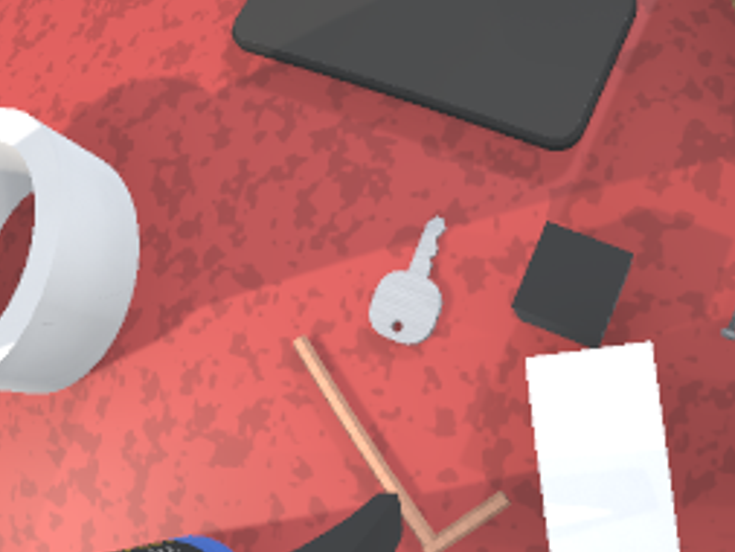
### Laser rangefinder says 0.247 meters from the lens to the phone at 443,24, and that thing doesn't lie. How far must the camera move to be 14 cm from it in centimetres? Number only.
10.7

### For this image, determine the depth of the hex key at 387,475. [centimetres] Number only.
22.2

